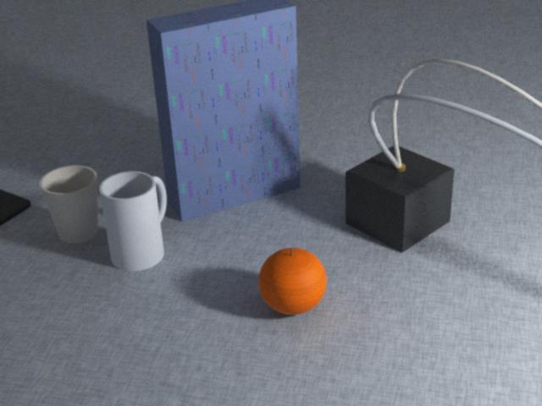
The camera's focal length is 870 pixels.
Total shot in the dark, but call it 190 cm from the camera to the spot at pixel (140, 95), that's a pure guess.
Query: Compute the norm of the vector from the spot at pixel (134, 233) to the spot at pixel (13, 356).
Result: Approx. 21 cm.
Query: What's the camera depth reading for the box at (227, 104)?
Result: Approx. 116.3 cm.
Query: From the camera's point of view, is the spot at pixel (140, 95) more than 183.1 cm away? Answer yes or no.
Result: No.
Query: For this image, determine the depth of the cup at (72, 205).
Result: Approx. 114.5 cm.
